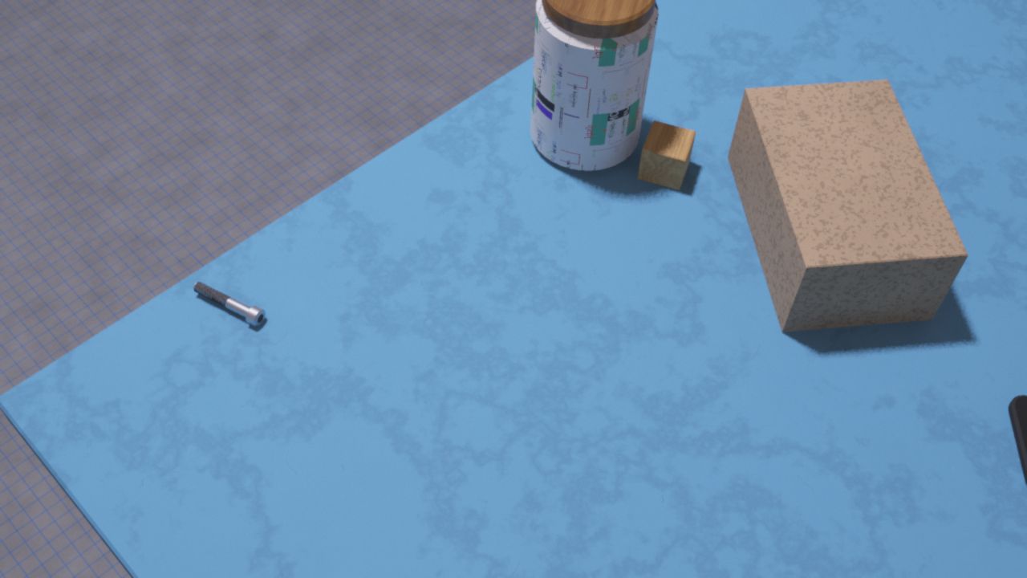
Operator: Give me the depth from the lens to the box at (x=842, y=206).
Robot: ~72.3 centimetres
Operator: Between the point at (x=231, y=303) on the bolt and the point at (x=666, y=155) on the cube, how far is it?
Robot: ~32.4 centimetres
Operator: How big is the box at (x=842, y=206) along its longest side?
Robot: ~17.8 centimetres
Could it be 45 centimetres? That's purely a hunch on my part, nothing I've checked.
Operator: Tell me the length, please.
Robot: ~17.8 centimetres
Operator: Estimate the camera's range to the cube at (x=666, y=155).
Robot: ~80.2 centimetres
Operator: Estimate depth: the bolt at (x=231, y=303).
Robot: ~74.2 centimetres
